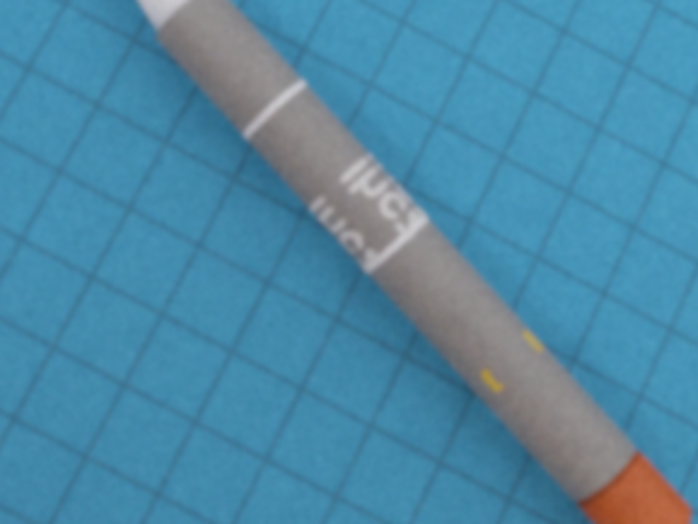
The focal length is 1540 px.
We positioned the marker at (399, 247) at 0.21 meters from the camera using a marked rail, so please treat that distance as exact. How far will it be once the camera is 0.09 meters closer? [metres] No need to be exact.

0.12 meters

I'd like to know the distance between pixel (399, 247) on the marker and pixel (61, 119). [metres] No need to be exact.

roughly 0.05 meters

